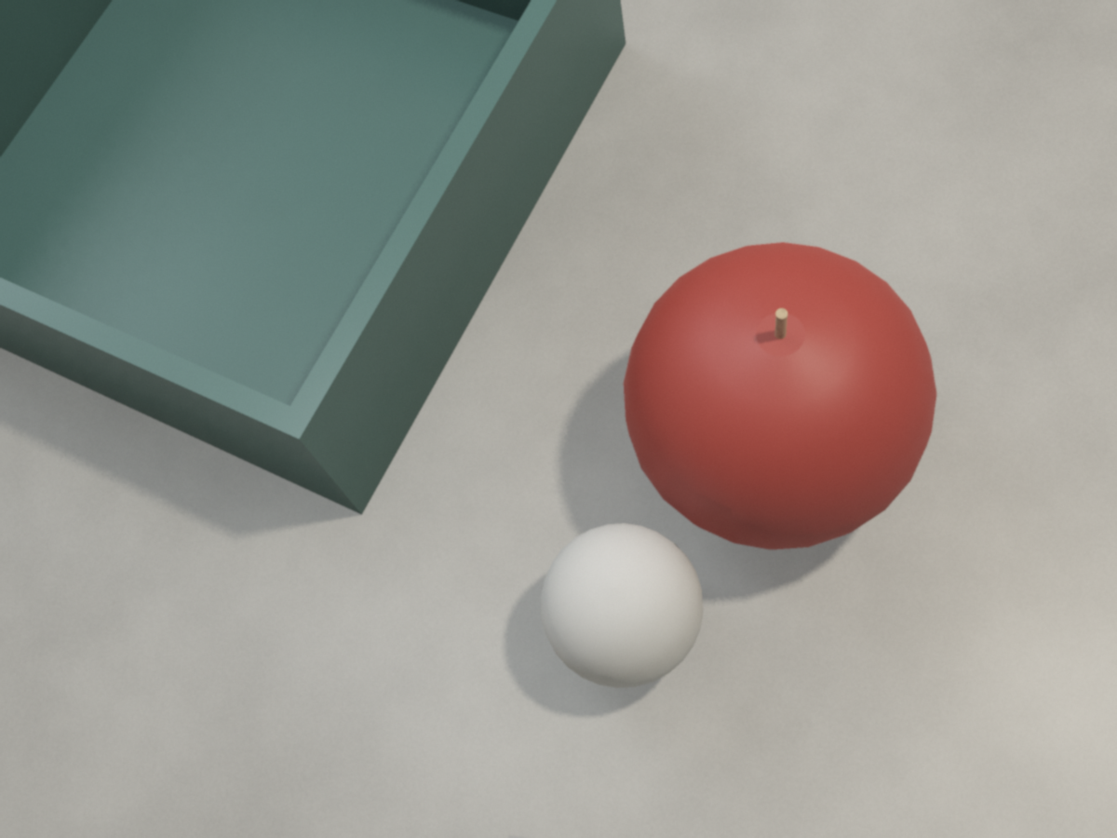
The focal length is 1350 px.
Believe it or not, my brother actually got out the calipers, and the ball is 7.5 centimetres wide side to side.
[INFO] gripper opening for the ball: 7.5 centimetres
